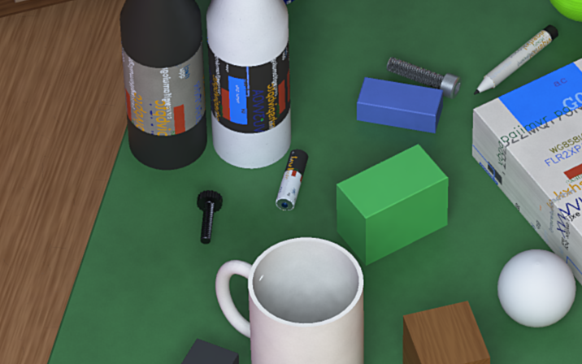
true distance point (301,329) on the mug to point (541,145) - 0.29 m
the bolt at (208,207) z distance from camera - 2.96 m
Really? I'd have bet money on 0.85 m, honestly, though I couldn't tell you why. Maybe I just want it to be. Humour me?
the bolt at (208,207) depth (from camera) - 2.96 m
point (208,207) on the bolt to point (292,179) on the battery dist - 0.07 m
